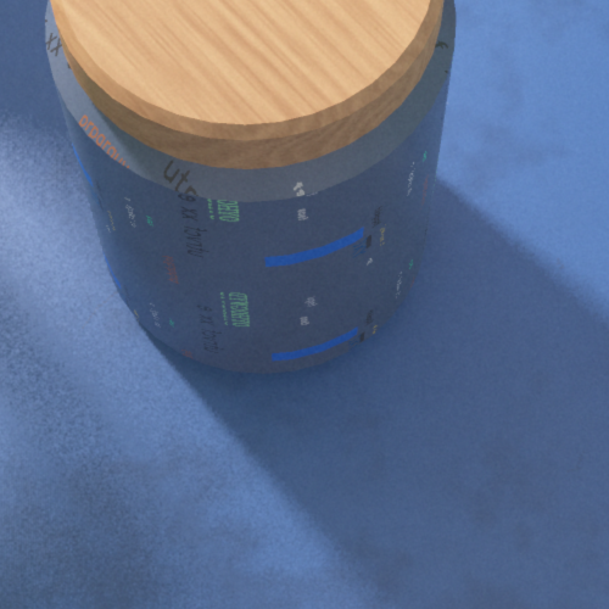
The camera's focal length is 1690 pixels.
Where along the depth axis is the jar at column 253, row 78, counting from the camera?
About 0.291 m
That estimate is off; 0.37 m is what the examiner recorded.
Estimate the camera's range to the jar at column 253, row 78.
0.37 m
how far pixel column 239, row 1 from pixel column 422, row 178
About 0.078 m
